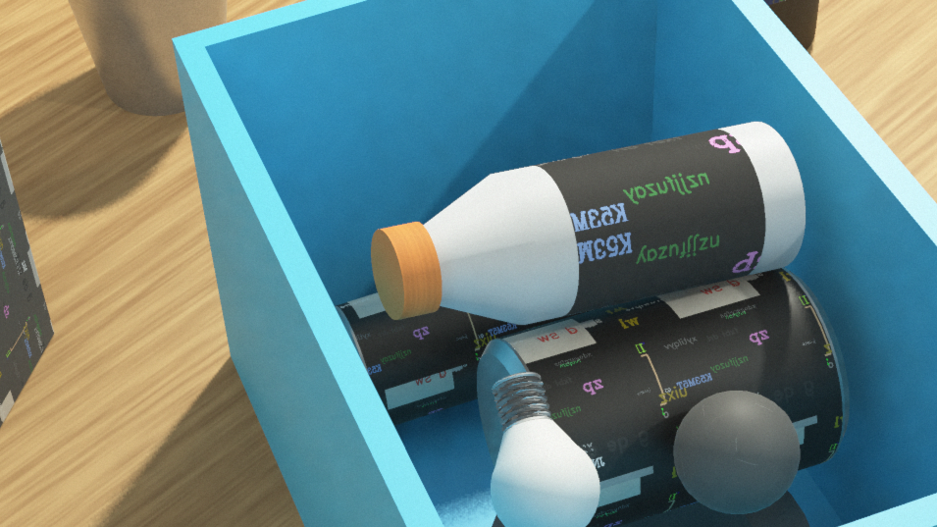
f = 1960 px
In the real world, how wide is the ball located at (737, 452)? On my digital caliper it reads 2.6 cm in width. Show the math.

Actual size ≈ 2.6 cm (as stated)
Answer: 2.6 cm
